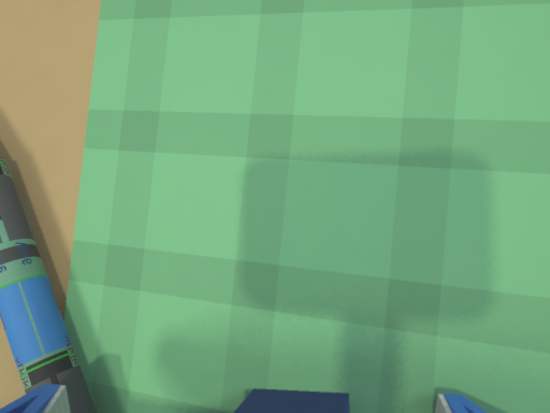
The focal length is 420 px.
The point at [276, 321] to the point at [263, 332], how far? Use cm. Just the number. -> 0.5
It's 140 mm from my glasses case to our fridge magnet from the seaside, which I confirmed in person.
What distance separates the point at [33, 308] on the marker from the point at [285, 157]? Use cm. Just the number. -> 8.7
